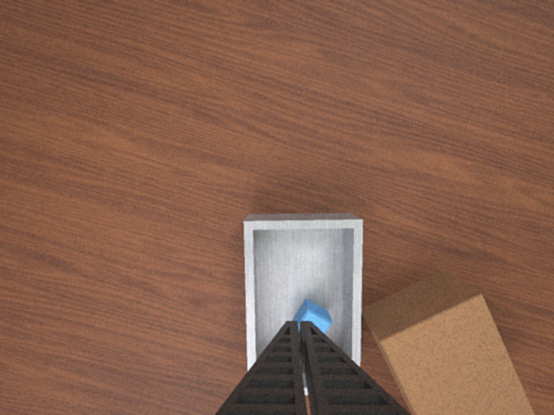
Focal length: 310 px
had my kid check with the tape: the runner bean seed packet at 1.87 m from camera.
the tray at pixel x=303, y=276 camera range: 0.25 m.
